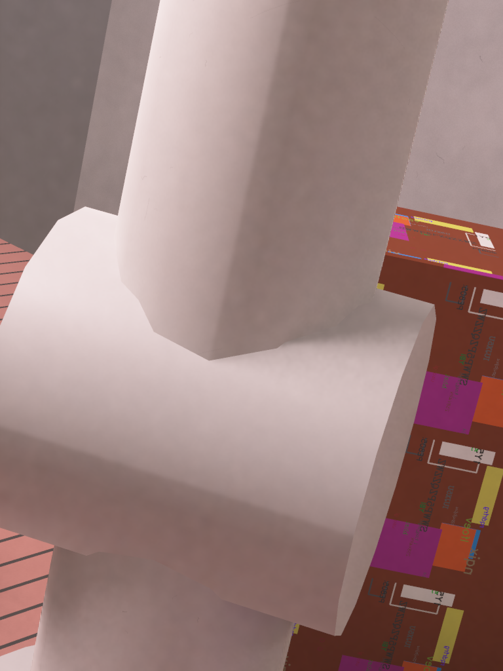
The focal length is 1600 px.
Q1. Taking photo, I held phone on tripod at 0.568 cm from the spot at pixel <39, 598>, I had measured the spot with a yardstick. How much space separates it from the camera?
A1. Roughly 0.568 meters. The 0.568 cm figure must have the wrong number or unit.

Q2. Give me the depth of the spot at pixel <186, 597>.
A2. 0.386 meters

